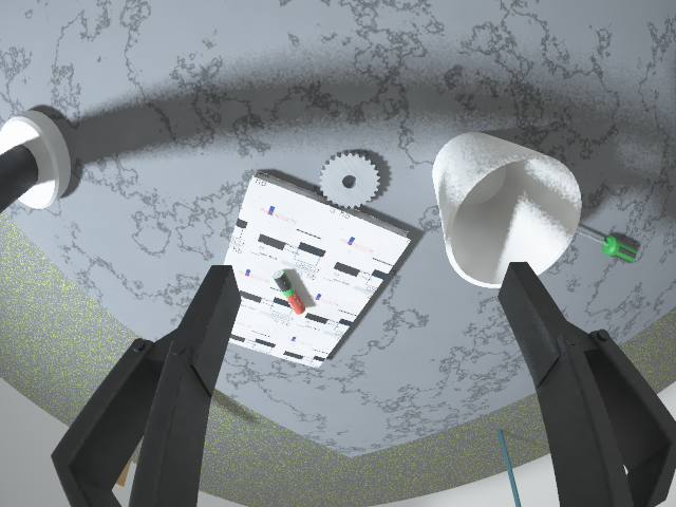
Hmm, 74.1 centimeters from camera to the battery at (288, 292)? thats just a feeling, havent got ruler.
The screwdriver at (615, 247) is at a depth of 24.7 centimeters.
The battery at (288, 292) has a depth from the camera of 26.9 centimeters.
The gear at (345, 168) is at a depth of 22.2 centimeters.
